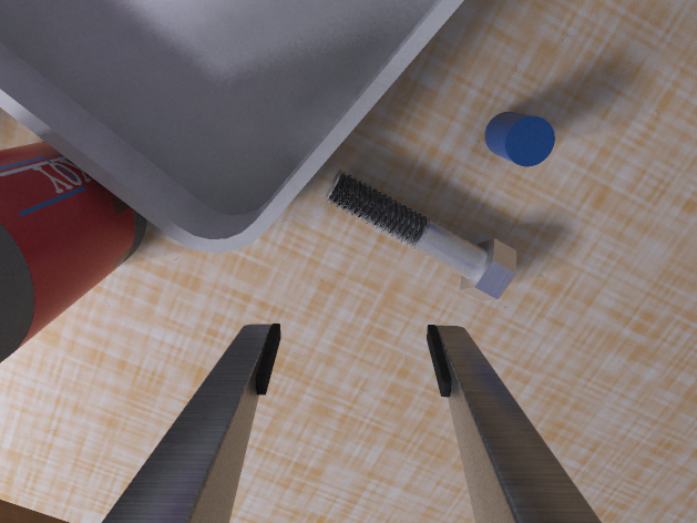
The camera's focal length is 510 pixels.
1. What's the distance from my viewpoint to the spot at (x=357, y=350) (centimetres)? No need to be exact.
26 cm
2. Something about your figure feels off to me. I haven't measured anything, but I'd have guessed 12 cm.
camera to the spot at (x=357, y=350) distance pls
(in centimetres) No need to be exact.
26 cm
